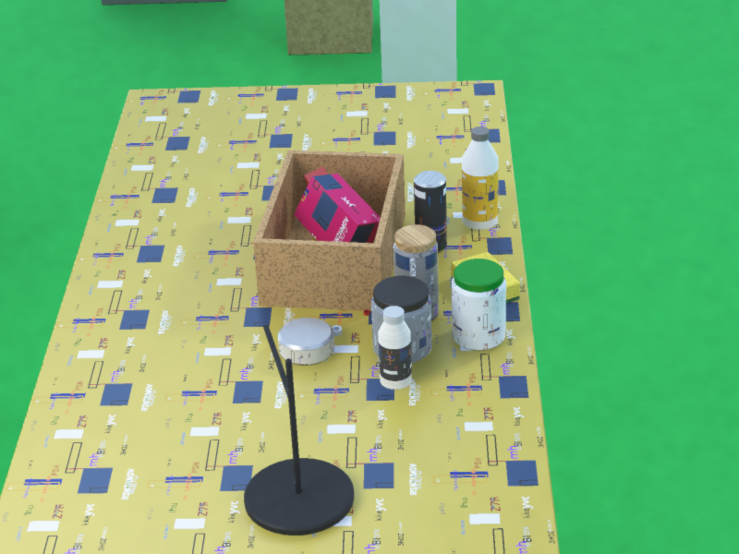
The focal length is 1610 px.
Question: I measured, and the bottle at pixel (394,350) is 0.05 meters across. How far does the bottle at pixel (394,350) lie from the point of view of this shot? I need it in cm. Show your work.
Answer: True size = 5.0 cm (as stated)
Opposite edges: (379, 348), (410, 347)
Size in pixels = sqrt((410 - 379)**2 + (348 - 347)**2) = 31 px
Depth = focal length * true size / size in pixels = 1610 * 5.0 / 31 = 259.7 cm
